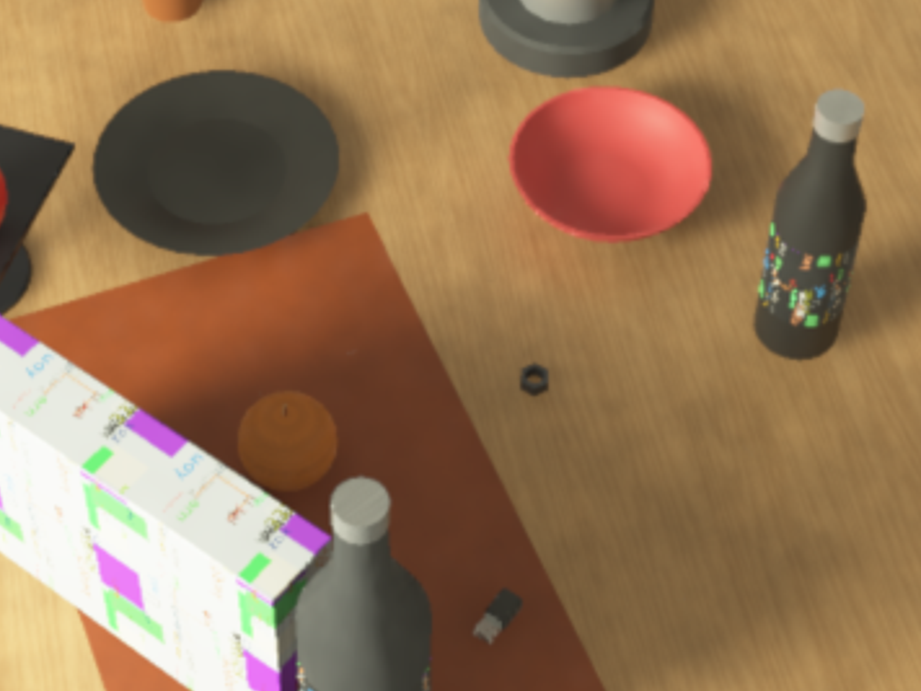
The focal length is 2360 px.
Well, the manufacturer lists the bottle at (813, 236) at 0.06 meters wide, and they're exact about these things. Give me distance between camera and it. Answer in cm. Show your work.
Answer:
True size ≈ 6.0 cm (as stated)
Edges: (774, 215), (860, 234)
Apparent size = √((860 − 774)² + (234 − 215)²) = 88 px
Depth = focal length × true size / apparent size = 2360 × 6.0 / 88 = 160.9 cm
